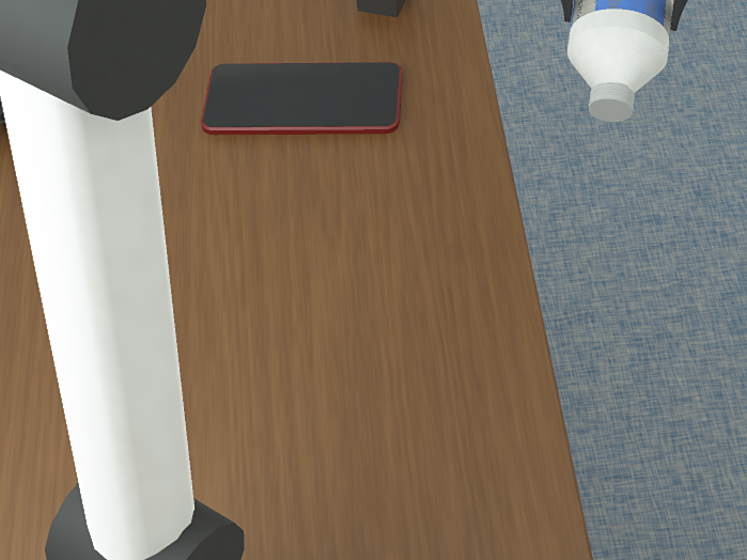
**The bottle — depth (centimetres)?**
approximately 89 centimeters

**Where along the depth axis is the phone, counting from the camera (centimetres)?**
approximately 103 centimeters

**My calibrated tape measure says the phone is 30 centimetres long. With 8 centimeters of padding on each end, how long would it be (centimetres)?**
46 centimeters

